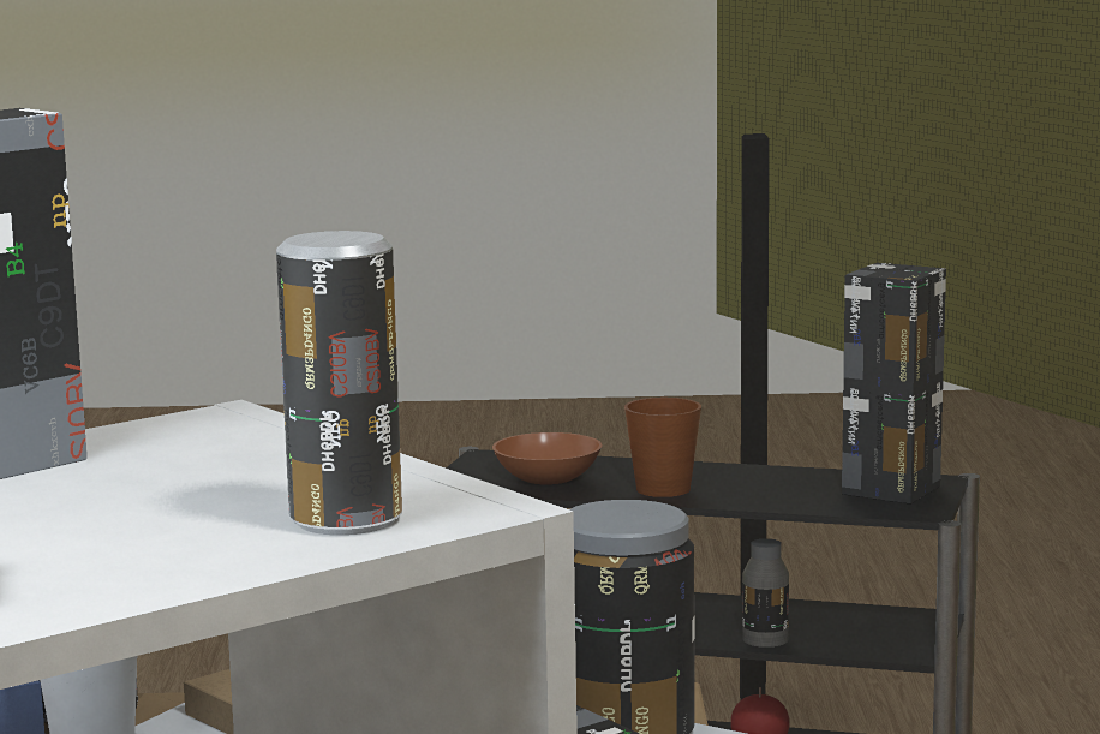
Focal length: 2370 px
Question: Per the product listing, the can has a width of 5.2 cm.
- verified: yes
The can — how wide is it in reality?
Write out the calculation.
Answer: Real span = 5.2 cm (as stated)
Answer: 5.2 cm
